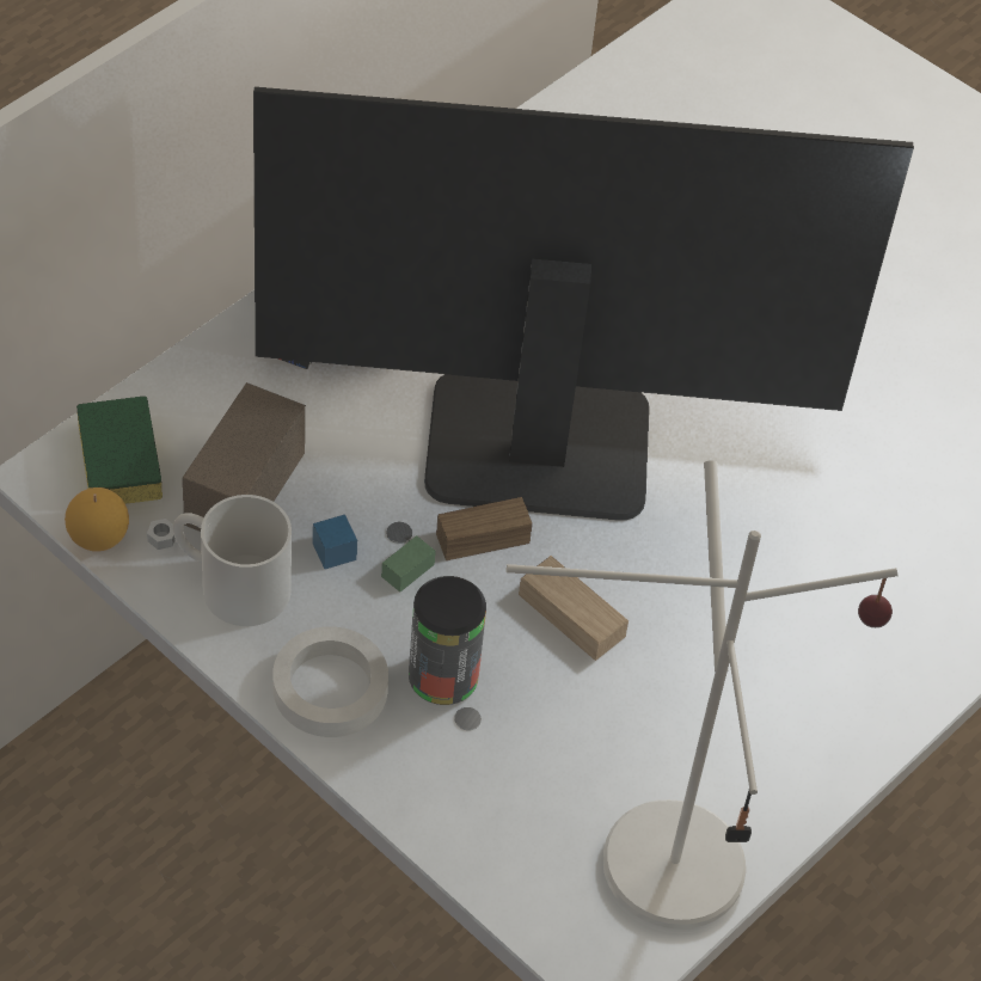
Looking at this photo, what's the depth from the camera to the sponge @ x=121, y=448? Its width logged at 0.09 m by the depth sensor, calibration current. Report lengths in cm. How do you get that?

Physical size = 9.0 cm, as given
Edge pixels: (84, 457), (155, 446)
Size in the image = sqrt((155 - 84)**2 + (457 - 446)**2) = 72 px
Focal length ~ 2530 px
Depth = focal length * physical size / size in the image = 2530 * 9.0 / 72 = 316.2 cm
